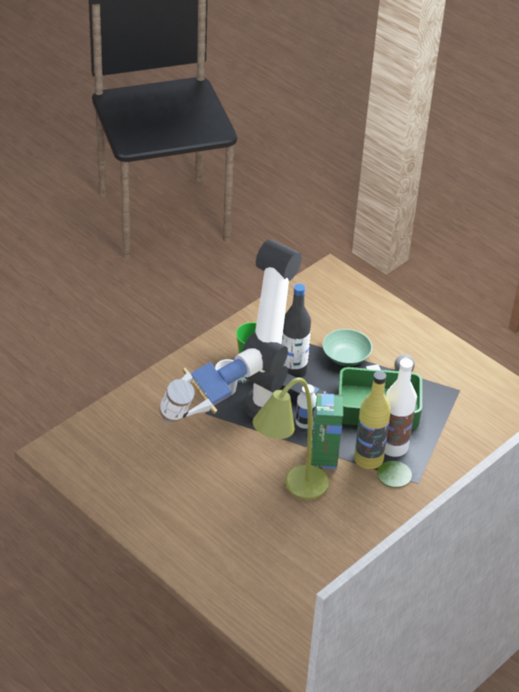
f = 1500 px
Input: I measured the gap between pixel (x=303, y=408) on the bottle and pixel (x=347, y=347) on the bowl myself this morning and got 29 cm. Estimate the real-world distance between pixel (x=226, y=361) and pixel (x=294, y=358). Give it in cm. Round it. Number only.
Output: 16
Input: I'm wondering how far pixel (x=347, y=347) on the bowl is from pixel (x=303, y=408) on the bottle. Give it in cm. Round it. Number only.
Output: 29
